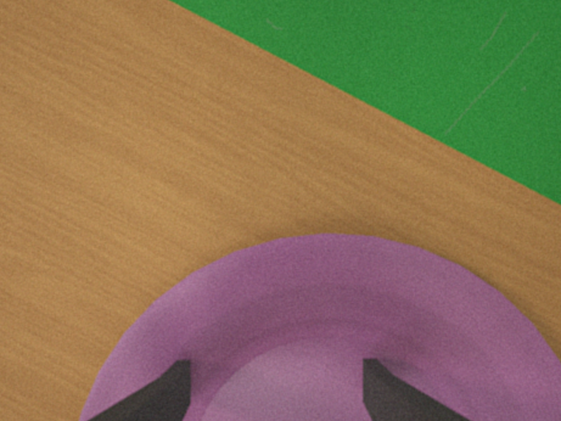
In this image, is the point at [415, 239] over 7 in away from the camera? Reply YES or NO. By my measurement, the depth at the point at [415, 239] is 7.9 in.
YES
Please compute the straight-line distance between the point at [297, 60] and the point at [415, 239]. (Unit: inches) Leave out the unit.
4.9
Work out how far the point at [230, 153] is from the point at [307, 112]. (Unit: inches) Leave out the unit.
2
